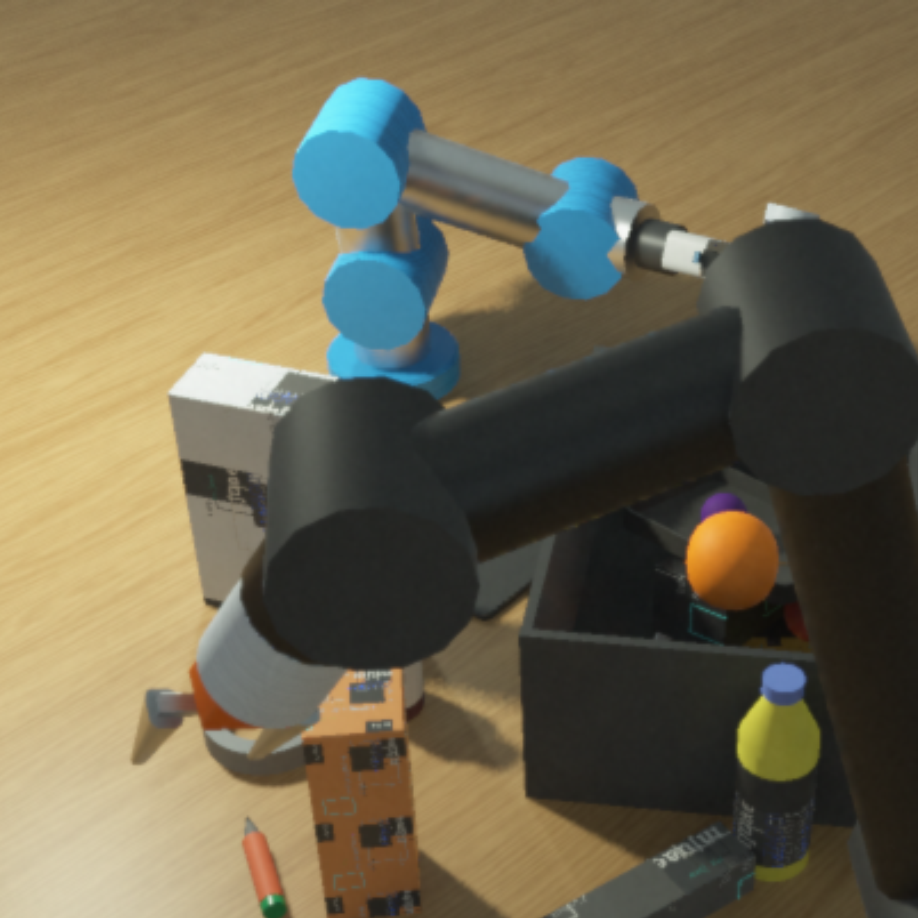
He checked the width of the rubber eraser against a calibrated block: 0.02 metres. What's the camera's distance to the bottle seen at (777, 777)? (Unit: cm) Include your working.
True size ≈ 5.8 cm
Edges: (736, 770), (816, 775)
Size in pixels = √((816 - 736)² + (775 - 770)²) = 80 px
Focal length ≈ 1890 px
Distance = focal length · true size / size in pixels = 1890 · 5.8 / 80 = 137.0 cm
